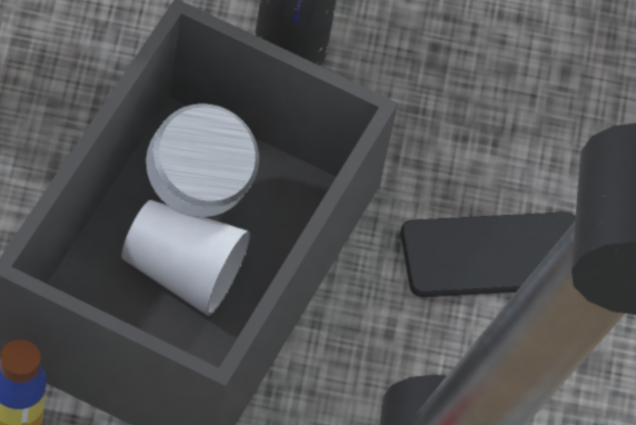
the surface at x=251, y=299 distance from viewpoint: 290 cm
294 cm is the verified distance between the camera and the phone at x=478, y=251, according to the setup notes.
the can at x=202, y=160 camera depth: 284 cm
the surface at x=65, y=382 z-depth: 282 cm
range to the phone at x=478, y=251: 294 cm
